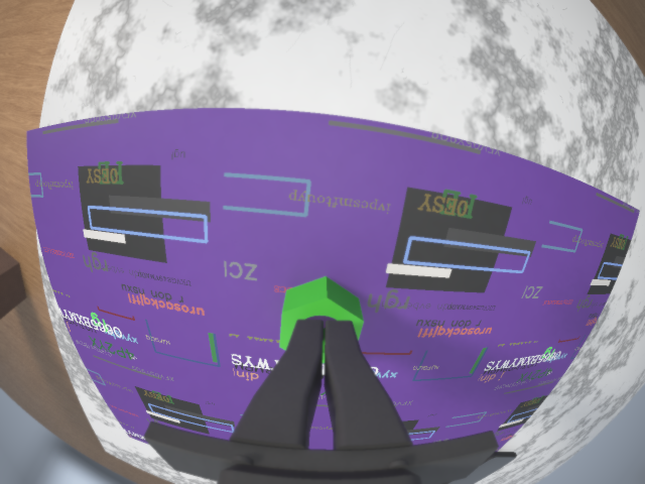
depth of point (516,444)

~0.207 m

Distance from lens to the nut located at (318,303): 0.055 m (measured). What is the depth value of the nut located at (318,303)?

0.055 m

